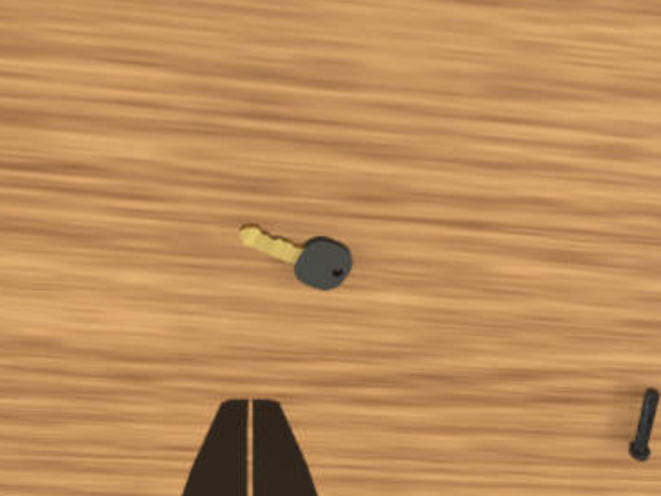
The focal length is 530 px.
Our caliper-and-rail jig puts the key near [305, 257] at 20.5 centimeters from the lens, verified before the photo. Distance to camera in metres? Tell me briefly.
The camera is 0.205 metres from the key near [305, 257].
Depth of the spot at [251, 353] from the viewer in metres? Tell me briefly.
That's 0.234 metres.
